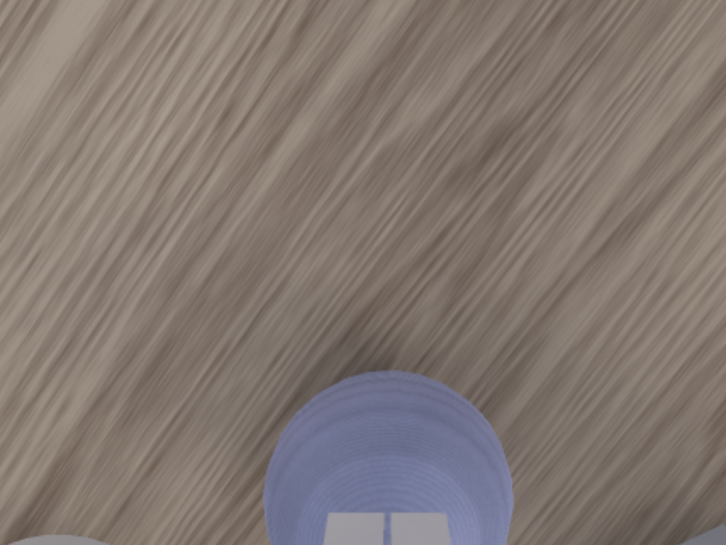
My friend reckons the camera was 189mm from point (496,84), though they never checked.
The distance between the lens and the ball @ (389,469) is 164mm.
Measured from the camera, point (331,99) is 201mm away.
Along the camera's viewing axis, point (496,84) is 199mm out.
